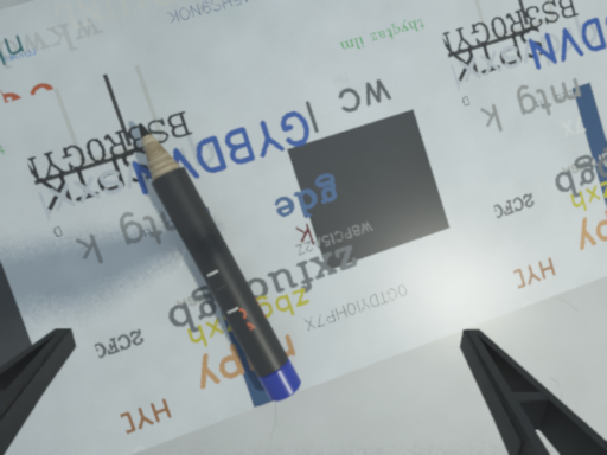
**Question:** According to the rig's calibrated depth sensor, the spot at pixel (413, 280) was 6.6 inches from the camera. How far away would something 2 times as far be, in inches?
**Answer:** That would be 13.2 inches.

